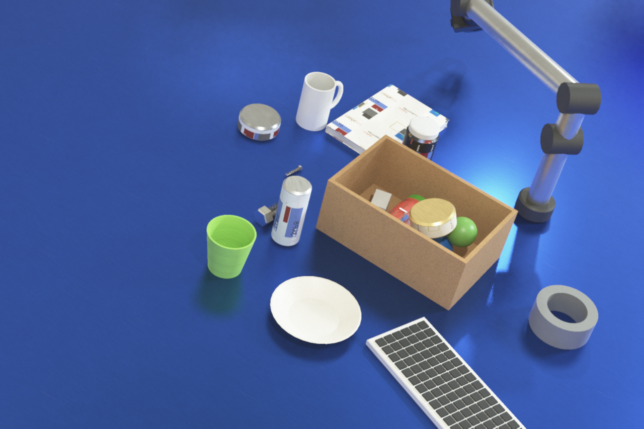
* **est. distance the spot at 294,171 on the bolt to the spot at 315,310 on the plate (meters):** 0.37
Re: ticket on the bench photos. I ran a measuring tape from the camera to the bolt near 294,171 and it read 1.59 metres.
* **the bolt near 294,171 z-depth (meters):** 1.59
